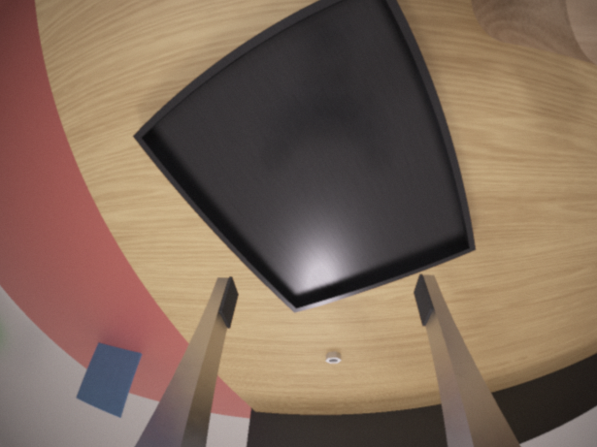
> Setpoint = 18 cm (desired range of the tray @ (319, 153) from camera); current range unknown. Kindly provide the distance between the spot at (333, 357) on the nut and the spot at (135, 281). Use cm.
Approximately 165.4 cm
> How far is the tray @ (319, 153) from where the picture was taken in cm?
Approximately 15.1 cm
